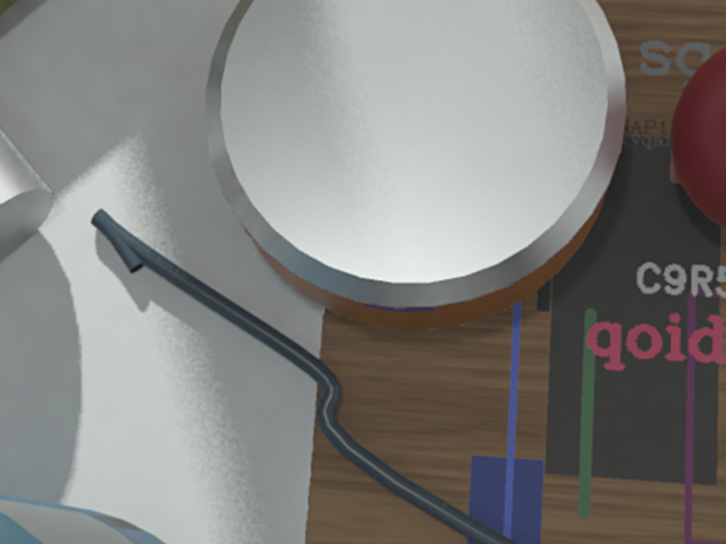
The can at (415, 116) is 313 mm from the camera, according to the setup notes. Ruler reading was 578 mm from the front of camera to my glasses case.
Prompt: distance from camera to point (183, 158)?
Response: 356 mm.

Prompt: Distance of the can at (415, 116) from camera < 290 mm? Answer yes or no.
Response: No.

